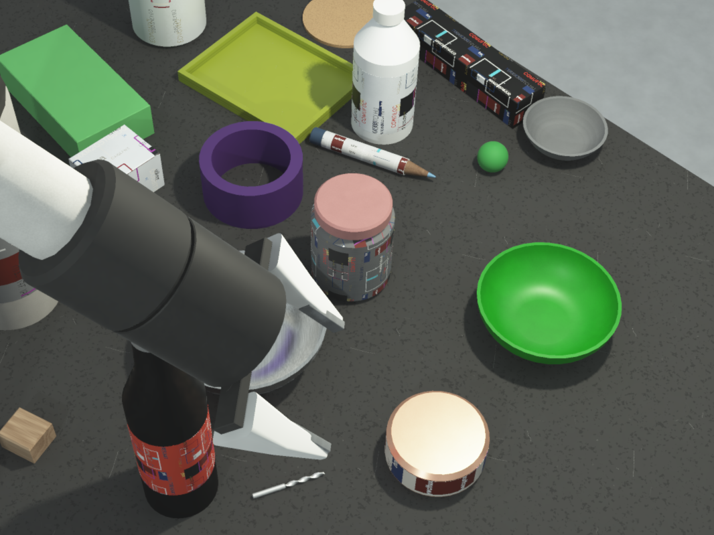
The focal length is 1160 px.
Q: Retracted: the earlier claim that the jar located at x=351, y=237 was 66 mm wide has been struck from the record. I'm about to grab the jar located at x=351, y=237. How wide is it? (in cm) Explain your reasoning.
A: Distance ≈ 101.9 cm
Edges: (311, 237), (392, 237)
Apparent span = 392 - 311 = 81 px
Physical span = distance × apparent span / focal length = 101.9 × 81 / 1160 = 7.1 cm
